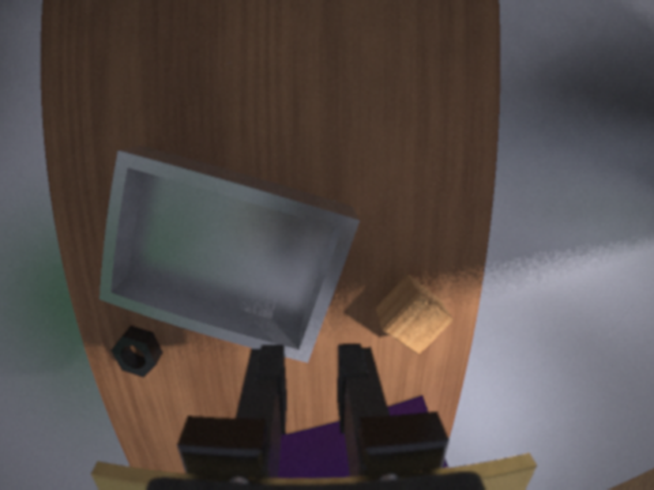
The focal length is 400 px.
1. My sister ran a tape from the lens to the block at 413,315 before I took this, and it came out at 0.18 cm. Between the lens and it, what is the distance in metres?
Roughly 0.185 m. The 0.18 cm figure must have the wrong number or unit.
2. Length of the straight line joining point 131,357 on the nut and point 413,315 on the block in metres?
About 0.165 m apart.
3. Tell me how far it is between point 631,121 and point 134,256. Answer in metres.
It's about 0.299 m.
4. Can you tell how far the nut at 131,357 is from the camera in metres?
About 0.212 m.
